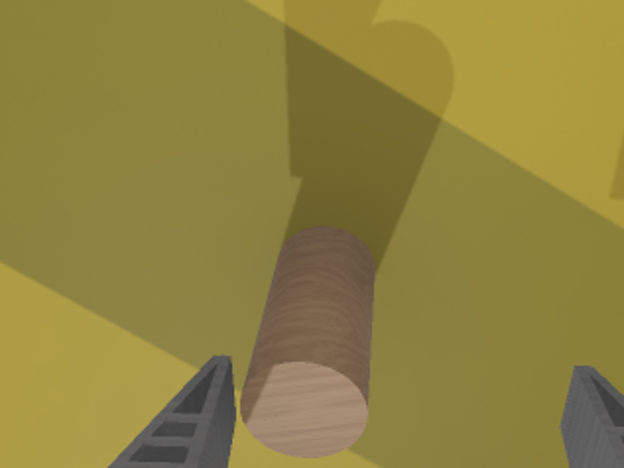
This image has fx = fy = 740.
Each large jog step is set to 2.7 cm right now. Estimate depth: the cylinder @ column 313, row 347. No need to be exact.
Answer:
15 cm.
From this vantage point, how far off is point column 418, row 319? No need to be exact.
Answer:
20 cm.
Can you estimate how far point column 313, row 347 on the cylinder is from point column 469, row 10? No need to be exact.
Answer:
8 cm.
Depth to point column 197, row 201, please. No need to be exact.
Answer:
19 cm.
